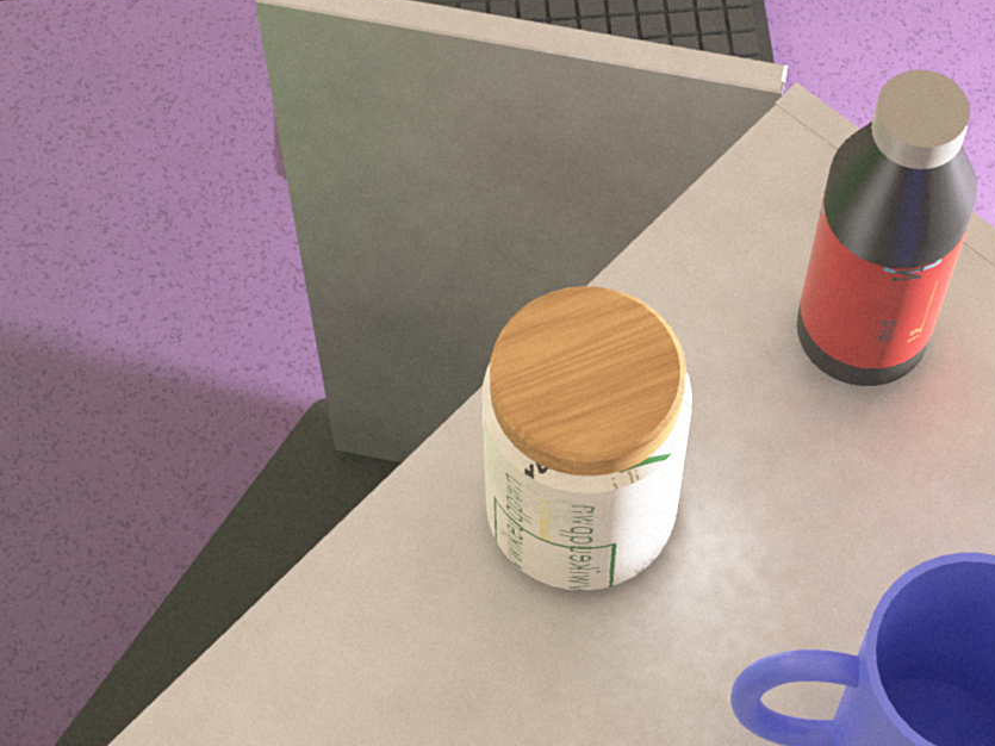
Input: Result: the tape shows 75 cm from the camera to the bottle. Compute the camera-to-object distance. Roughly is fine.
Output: Based on your figure, 75 cm.
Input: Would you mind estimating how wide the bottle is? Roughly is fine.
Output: 5 cm wide.
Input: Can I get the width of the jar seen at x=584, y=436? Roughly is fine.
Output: 7 cm wide.
